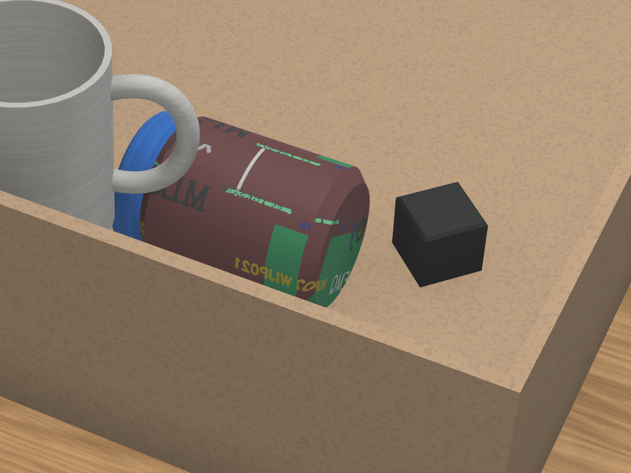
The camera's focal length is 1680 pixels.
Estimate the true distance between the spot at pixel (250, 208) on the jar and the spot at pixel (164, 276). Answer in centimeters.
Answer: approx. 10.5 cm
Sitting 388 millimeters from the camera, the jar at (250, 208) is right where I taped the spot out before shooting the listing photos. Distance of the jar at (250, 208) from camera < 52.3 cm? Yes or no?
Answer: yes
